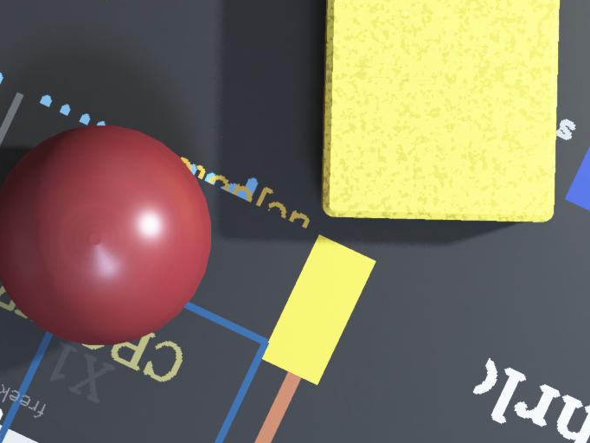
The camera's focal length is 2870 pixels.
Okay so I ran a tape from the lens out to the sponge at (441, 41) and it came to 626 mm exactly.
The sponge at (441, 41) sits 626 mm from the camera.
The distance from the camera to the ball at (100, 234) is 600 mm.
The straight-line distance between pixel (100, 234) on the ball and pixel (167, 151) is 29 mm.
